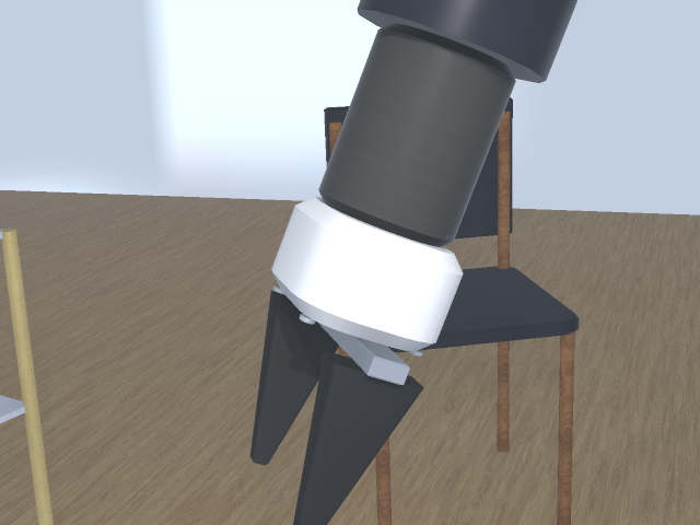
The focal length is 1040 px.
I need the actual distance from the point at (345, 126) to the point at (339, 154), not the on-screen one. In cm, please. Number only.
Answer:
1
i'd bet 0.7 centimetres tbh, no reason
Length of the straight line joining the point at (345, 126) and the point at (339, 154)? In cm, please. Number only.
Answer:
1
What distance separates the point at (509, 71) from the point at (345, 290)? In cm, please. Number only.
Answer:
8.3
